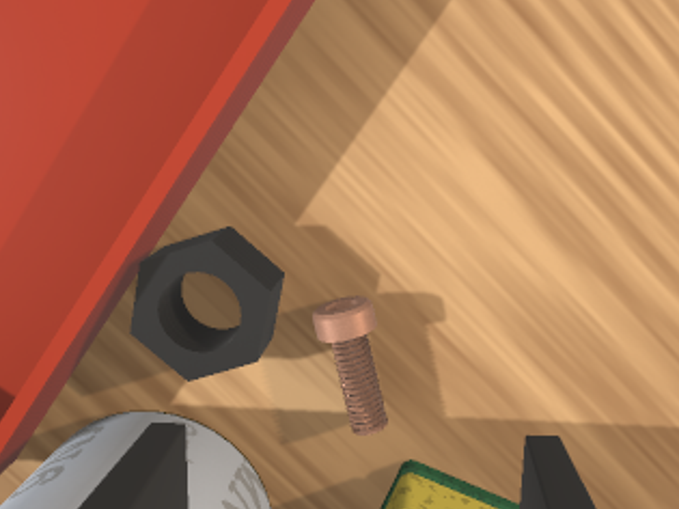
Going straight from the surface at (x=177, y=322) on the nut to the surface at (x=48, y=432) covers 2 in.
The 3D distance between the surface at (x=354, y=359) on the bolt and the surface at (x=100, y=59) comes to 4 in.
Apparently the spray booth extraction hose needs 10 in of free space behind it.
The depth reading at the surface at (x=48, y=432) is 9 in.
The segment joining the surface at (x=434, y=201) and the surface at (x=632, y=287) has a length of 2 in.
